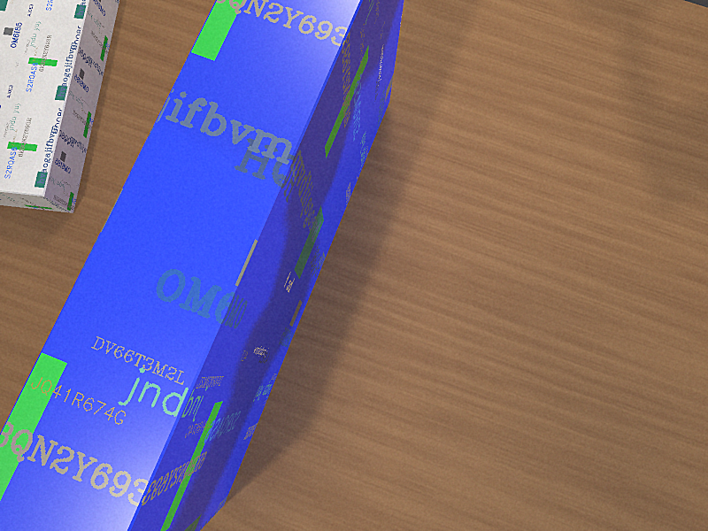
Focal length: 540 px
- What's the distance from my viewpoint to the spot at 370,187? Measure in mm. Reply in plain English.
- The spot at 370,187 sits about 396mm away.
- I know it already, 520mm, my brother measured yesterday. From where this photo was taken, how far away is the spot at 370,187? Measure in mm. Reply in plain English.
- 520mm from the camera.
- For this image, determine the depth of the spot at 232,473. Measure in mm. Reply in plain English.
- 440mm from the camera.
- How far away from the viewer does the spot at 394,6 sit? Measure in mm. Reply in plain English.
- The camera is 360mm from the spot at 394,6.
